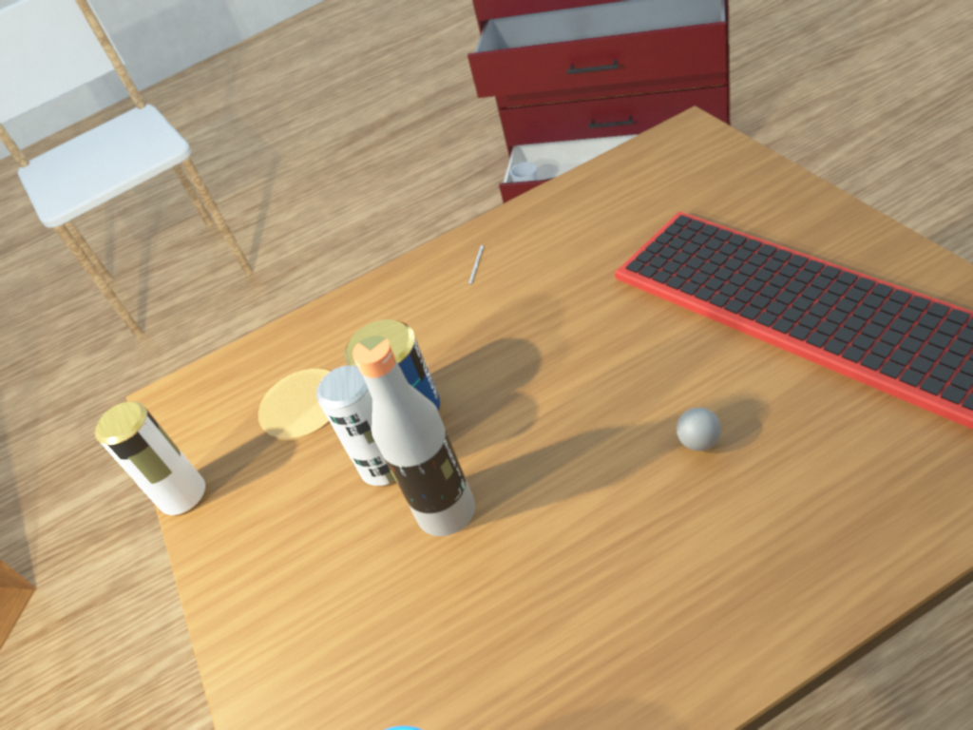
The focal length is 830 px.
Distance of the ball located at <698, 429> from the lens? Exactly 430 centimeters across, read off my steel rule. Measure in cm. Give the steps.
430 centimeters can't be right, so I'll go by the picture.
Actual span ≈ 4.0 cm
Opposite edges: (677, 429), (720, 429)
Apparent span = 720 - 677 = 43 px
Distance = focal length × actual span / apparent span = 830 × 4.0 / 43 = 77.2 cm
